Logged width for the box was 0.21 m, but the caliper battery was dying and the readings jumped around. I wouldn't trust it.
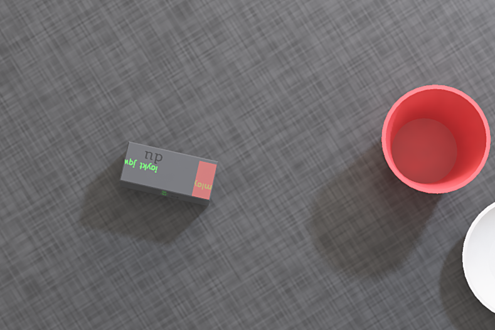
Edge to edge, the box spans 0.04 m.
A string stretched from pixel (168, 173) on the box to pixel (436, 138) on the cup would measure 0.22 m.
